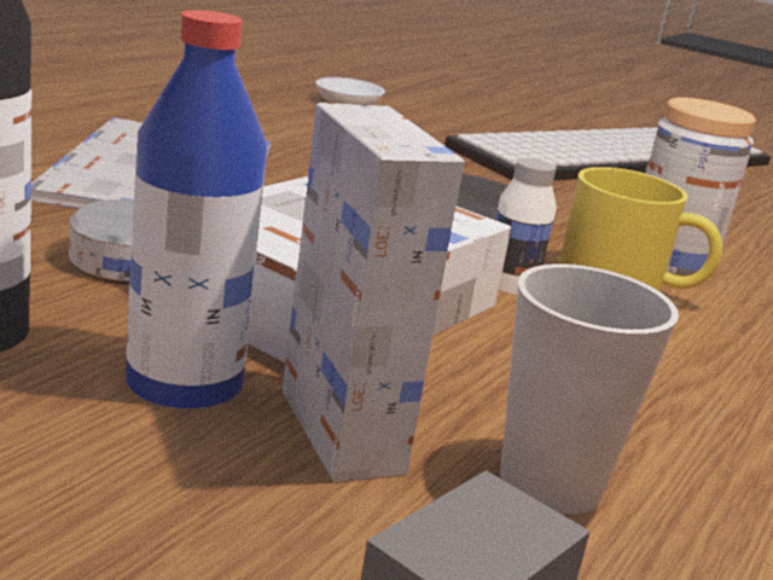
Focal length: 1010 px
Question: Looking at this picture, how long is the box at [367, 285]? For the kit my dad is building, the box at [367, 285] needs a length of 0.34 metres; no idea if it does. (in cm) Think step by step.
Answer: Depth ~ 52.3 cm
Edge pixels: (348, 480), (392, 110)
Span in pixels = sqrt((392 - 348)**2 + (480 - 110)**2) = 373 px
Real span = depth * span in pixels / focal length = 52.3 * 373 / 1010 = 19.3 cm
